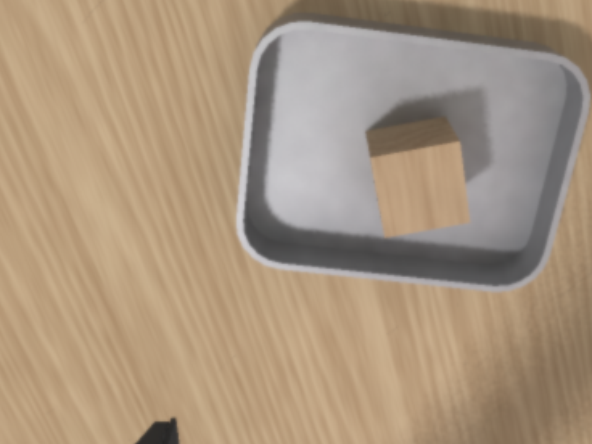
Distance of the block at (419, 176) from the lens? 30.5 cm
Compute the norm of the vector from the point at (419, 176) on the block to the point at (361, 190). 4.8 cm
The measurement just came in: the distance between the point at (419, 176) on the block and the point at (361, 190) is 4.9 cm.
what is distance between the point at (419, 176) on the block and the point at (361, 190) 4.9 cm
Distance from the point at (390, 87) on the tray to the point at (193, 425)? 21.8 cm
